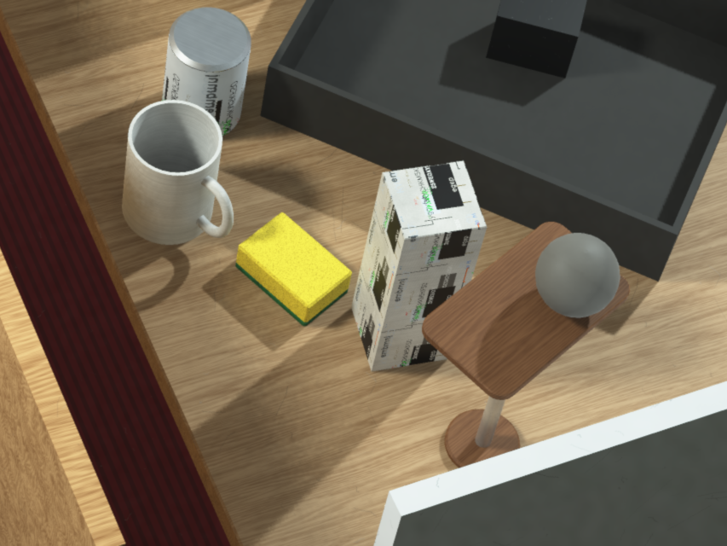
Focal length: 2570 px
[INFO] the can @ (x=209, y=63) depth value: 228 cm.
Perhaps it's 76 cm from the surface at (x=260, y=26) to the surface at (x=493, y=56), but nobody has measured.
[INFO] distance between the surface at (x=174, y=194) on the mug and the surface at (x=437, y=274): 25 cm.
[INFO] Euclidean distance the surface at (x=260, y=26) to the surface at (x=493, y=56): 23 cm.
